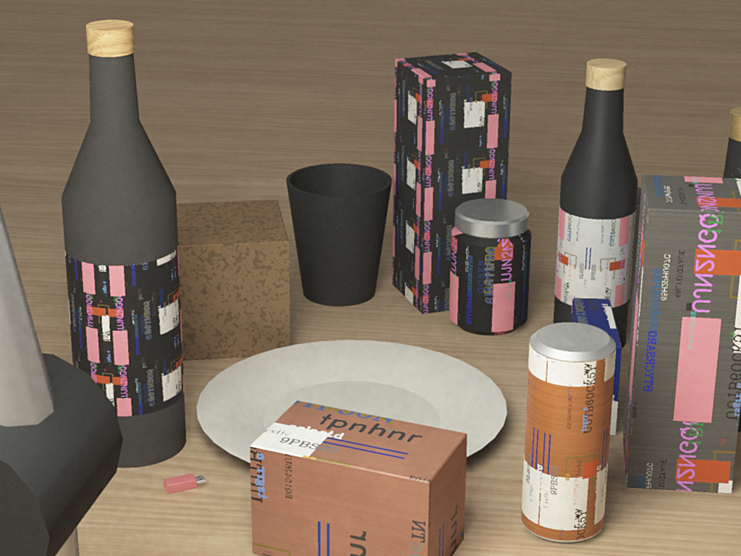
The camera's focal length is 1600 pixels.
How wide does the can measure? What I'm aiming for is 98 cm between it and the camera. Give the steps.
Depth ~ 100.0 cm
Endpoints: (525, 431), (609, 435)
Size in pixels = sqrt((609 - 525)**2 + (435 - 431)**2) = 84 px
True size = depth * size in pixels / focal length = 100.0 * 84 / 1600 = 5.2 cm
